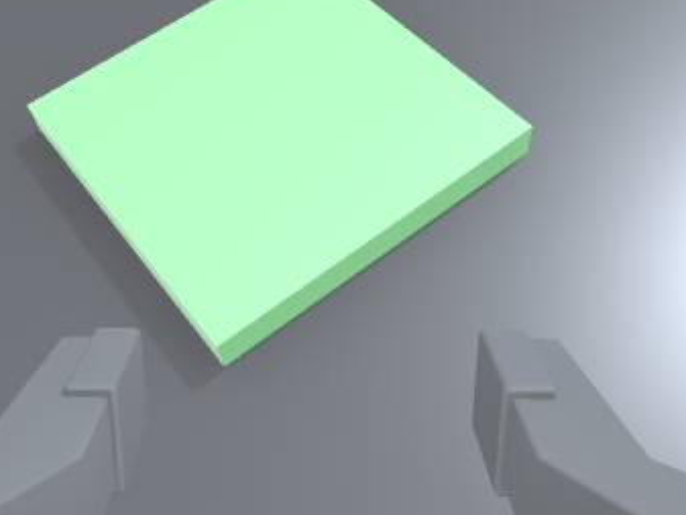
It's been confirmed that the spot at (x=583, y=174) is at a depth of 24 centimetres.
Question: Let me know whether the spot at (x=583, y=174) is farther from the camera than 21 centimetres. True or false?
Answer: True

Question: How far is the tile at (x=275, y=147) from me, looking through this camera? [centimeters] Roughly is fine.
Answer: It's 24 centimetres away.

